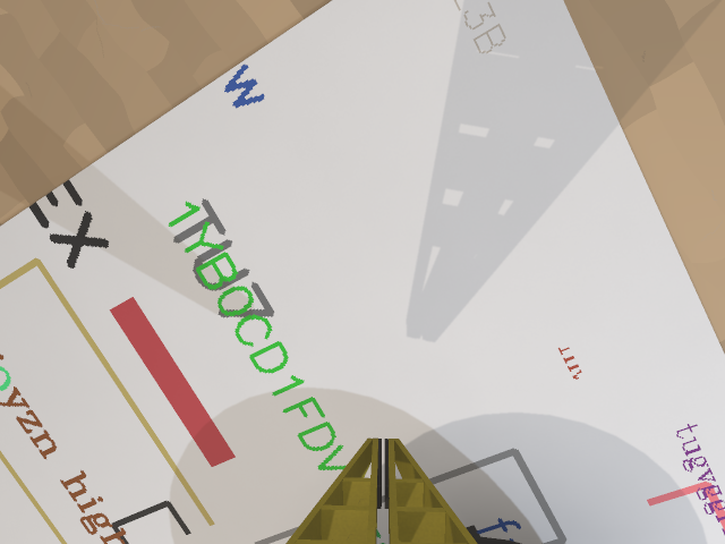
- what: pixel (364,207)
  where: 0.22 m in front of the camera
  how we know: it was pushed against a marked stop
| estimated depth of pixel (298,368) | 0.245 m |
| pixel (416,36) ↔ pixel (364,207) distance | 0.067 m |
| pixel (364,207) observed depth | 0.22 m |
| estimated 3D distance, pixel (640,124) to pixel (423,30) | 0.086 m |
